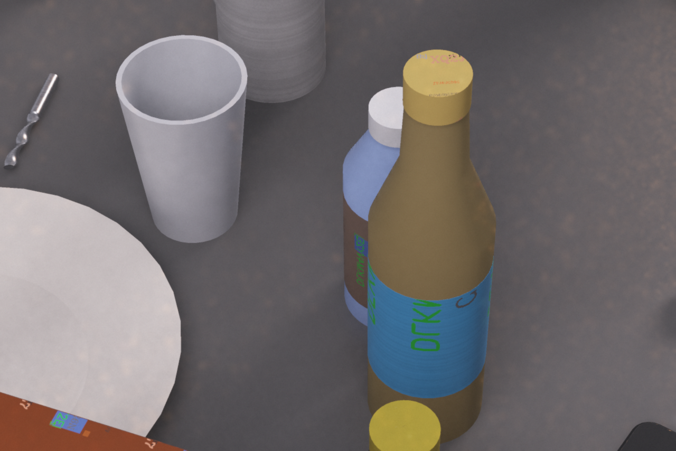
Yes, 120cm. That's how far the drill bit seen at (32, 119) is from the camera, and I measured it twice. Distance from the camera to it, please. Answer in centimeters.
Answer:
The camera is 120cm from the drill bit seen at (32, 119).
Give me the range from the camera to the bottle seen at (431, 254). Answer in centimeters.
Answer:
That's 90.8cm.
